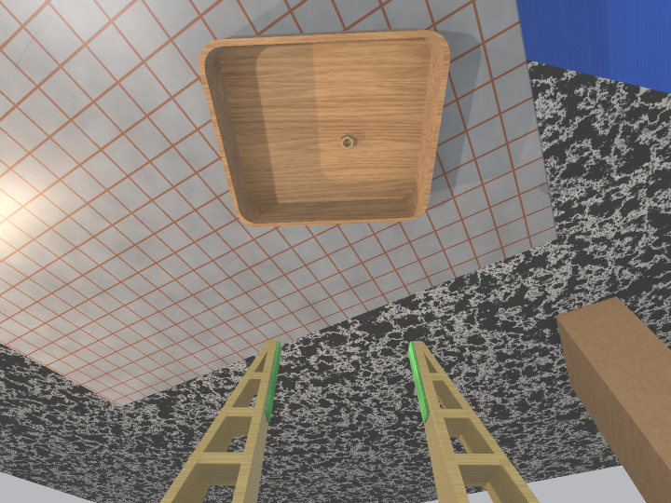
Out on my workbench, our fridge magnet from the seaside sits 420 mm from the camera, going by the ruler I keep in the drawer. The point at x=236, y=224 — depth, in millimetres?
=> approx. 423 mm
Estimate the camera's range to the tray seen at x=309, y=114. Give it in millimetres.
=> approx. 339 mm
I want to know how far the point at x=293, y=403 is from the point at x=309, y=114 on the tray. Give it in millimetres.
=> approx. 2476 mm
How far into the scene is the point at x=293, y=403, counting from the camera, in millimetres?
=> approx. 2428 mm
